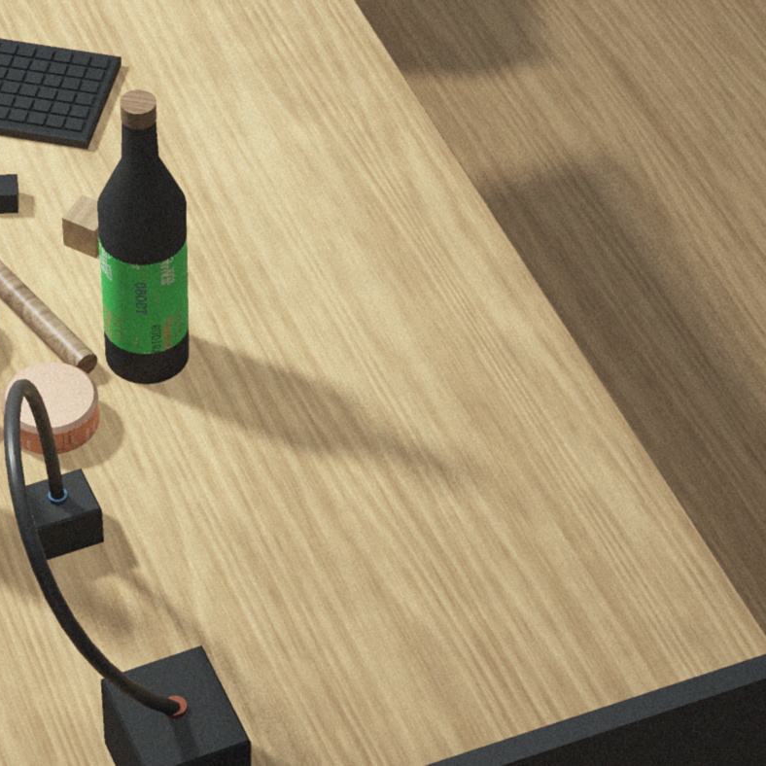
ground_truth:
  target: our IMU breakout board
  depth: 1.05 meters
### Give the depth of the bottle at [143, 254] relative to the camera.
2.18 meters

